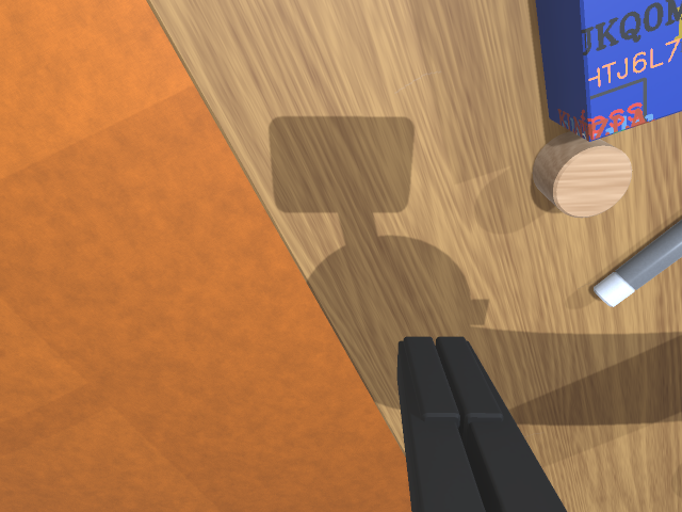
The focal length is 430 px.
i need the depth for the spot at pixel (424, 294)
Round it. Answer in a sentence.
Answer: The distance between the lens and the spot at pixel (424, 294) is 23 centimetres.
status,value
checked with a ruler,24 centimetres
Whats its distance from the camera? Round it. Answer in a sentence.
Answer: Measured from the camera, the spot at pixel (424, 294) is 24 centimetres away.
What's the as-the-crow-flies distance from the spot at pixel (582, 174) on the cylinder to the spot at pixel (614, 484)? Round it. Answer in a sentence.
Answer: Between the spot at pixel (582, 174) on the cylinder and the spot at pixel (614, 484), the distance is 28 centimetres.
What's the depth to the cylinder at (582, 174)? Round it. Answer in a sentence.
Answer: The camera sees the cylinder at (582, 174) at a depth of 18 centimetres.
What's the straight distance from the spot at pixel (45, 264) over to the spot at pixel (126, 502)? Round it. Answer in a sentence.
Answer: The direct distance between the spot at pixel (45, 264) and the spot at pixel (126, 502) works out to 133 centimetres.
